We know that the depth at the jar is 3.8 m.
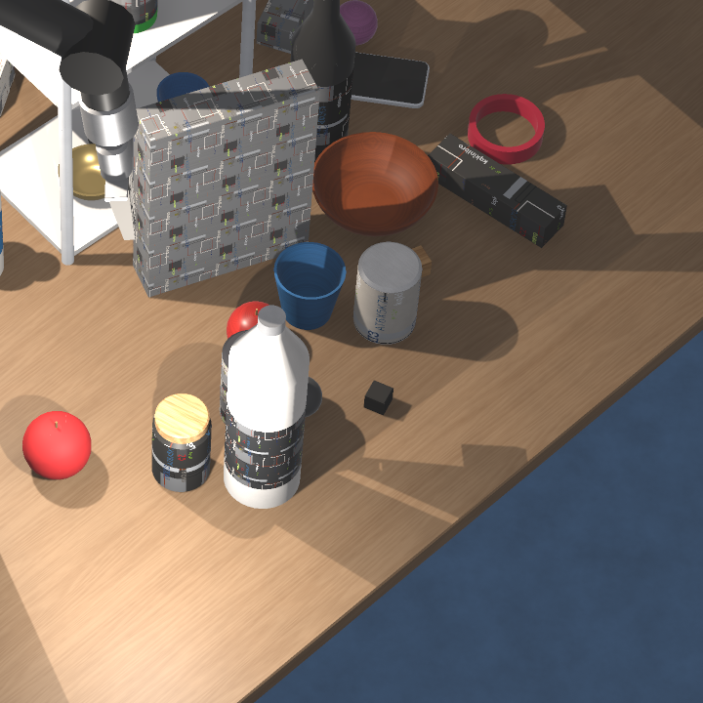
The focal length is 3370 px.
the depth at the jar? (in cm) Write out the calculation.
Depth = 380.0 cm (given)
So the depth is 380.0 cm.
